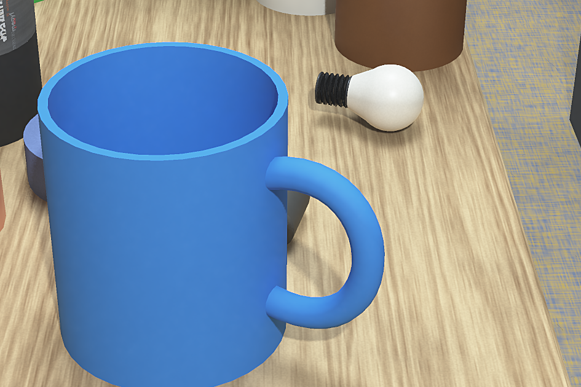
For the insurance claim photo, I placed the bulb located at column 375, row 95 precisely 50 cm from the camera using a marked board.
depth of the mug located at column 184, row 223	36 cm
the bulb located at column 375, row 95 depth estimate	50 cm
